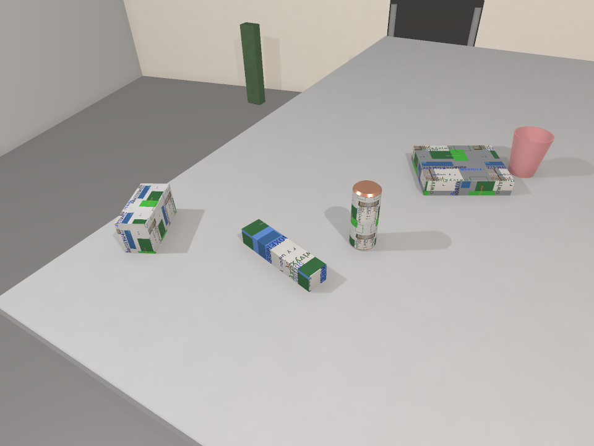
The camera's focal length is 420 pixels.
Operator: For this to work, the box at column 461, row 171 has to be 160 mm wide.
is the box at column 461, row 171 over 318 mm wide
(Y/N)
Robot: N
